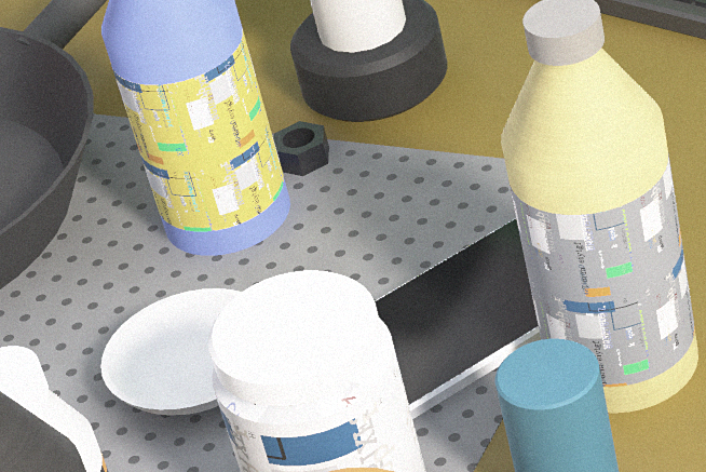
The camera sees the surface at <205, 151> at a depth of 107.1 centimetres.
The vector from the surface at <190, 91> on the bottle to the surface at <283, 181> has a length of 8.9 centimetres.
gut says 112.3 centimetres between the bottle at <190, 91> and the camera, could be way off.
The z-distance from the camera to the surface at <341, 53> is 116.4 centimetres.
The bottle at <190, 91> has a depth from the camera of 105 centimetres.
